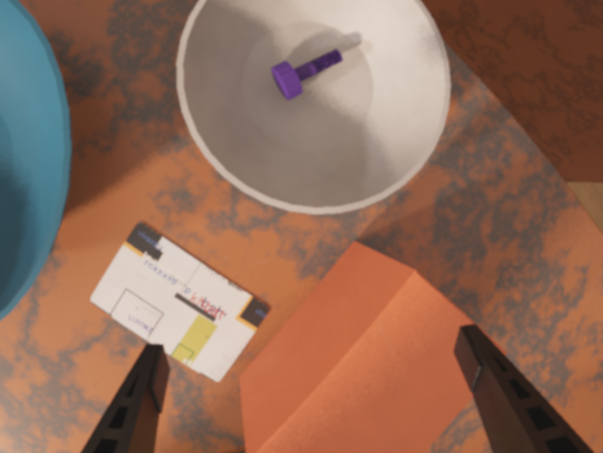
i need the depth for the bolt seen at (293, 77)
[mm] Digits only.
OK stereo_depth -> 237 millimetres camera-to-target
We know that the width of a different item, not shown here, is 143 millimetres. 237
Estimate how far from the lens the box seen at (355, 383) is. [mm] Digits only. 184
